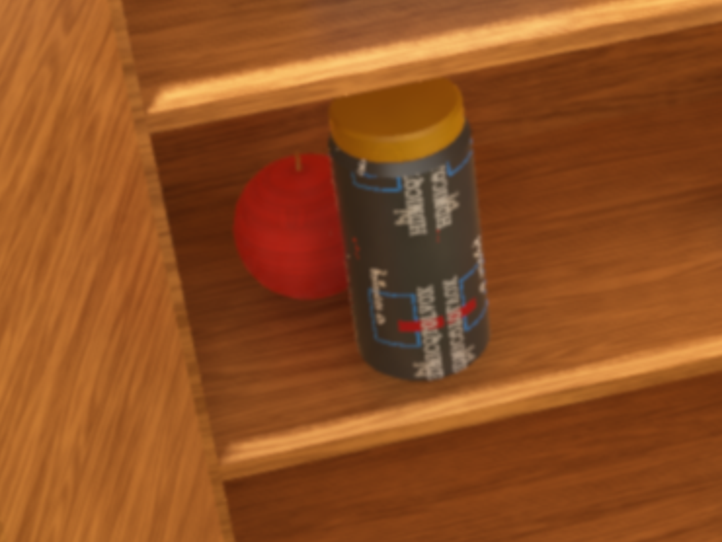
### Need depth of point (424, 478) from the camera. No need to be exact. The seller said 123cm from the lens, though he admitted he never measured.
The distance between the lens and point (424, 478) is 126cm.

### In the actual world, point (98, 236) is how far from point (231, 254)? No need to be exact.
The direct distance between point (98, 236) and point (231, 254) works out to 32cm.

